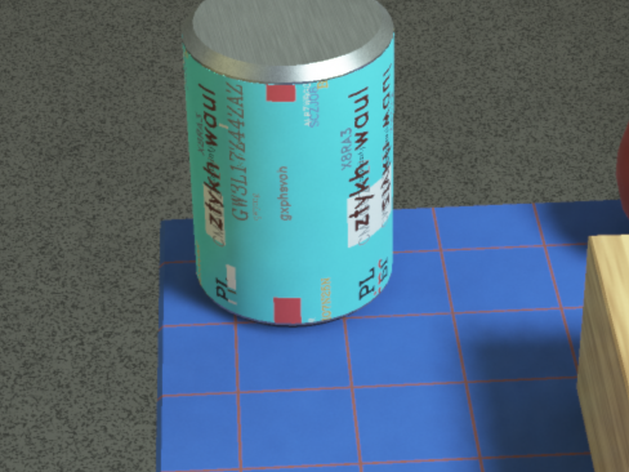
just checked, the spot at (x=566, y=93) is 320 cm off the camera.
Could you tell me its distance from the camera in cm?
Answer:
320 cm
